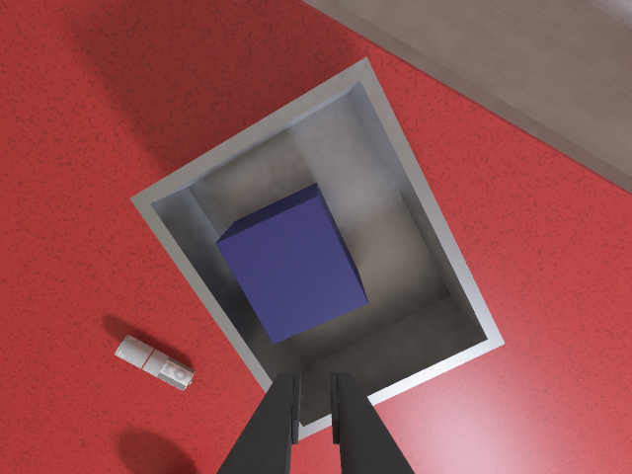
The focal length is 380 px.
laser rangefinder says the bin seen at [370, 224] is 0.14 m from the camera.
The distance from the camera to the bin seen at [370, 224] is 0.14 m.
